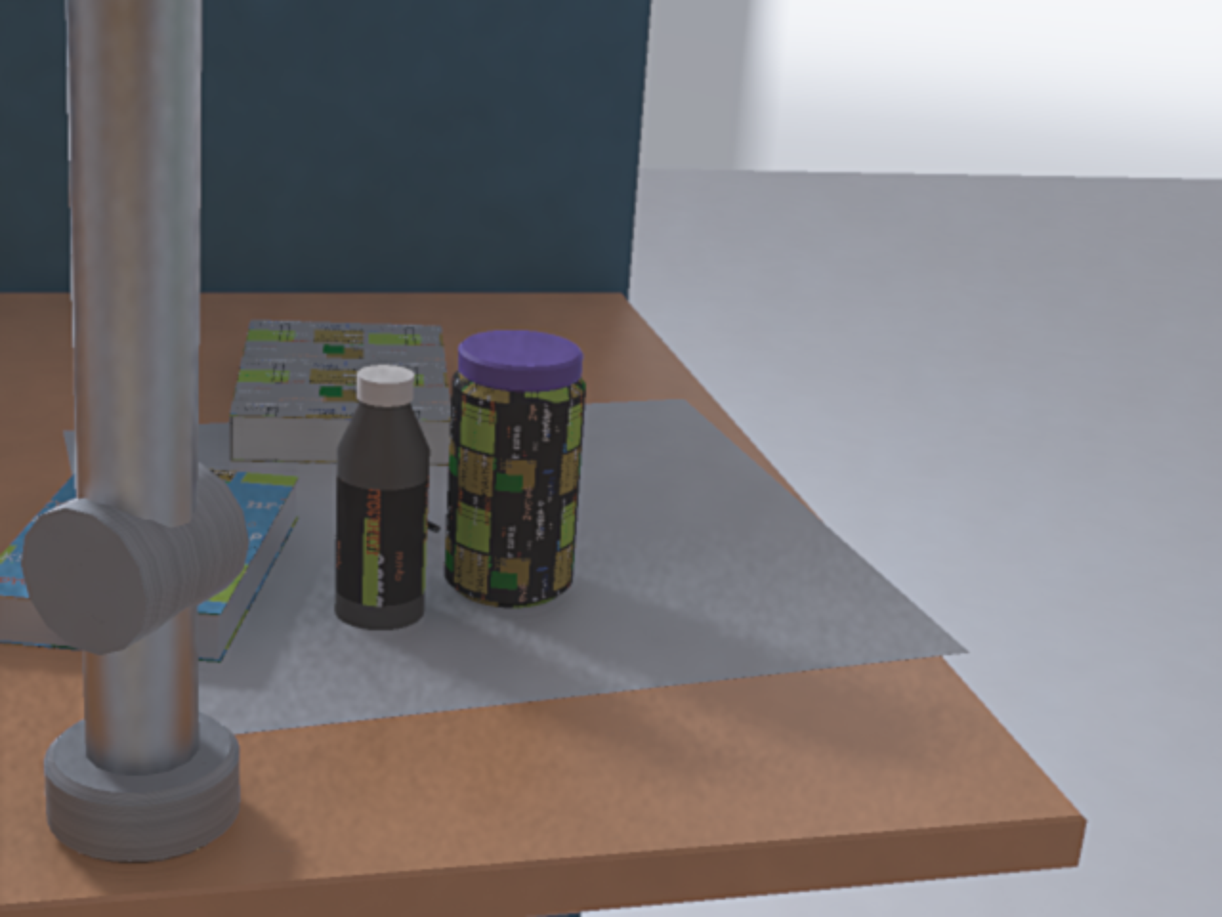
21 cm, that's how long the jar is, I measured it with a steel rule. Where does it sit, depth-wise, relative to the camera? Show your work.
Physical size: about 21.0 cm (from the question)
Edges: (509, 607), (521, 332)
Apparent size = sqrt((521 - 509)^2 + (607 - 332)^2) = 275 px
Focal length: about 1780 px
Distance = focal length * physical size / apparent size = 1780 * 21.0 / 275 = 135.9 cm
